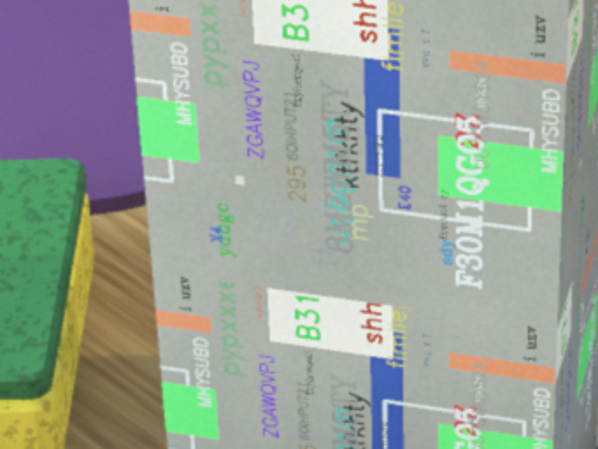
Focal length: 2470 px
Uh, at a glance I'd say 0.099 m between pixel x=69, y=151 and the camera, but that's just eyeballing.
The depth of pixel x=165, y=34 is 0.326 m.
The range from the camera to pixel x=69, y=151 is 0.533 m.
